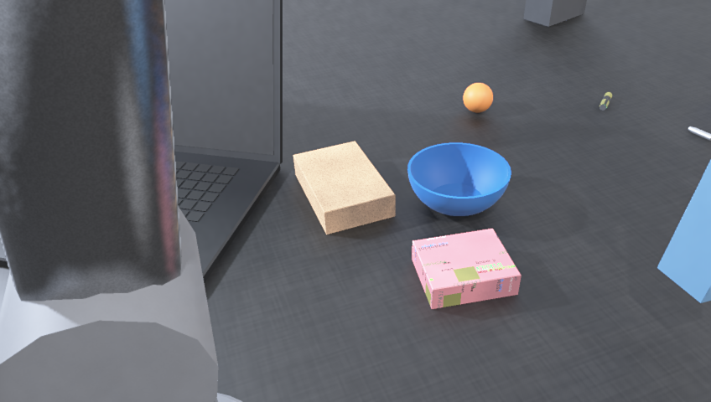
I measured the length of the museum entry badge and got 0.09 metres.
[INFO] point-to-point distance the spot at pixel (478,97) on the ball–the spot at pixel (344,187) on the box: 0.28 metres
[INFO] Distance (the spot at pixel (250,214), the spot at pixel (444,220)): 0.22 metres
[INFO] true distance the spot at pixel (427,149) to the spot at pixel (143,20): 0.5 metres
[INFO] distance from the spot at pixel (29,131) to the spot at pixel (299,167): 0.49 metres
